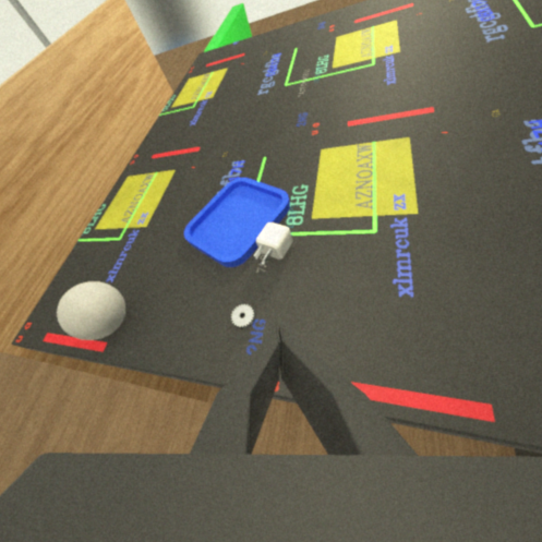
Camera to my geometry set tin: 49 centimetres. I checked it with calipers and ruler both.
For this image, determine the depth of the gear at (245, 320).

Looks like 26.7 centimetres.

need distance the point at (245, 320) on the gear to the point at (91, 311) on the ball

Just about 16.3 centimetres.

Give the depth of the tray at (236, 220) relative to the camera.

The tray at (236, 220) sits about 35.3 centimetres away.

